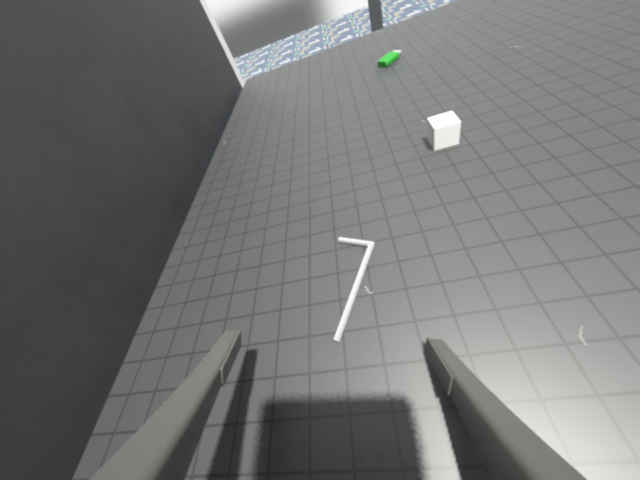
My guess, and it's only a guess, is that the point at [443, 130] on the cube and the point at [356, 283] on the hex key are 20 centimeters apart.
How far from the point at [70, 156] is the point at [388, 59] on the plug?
About 38 centimeters apart.

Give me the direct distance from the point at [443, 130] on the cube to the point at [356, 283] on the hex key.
It's about 15 centimeters.

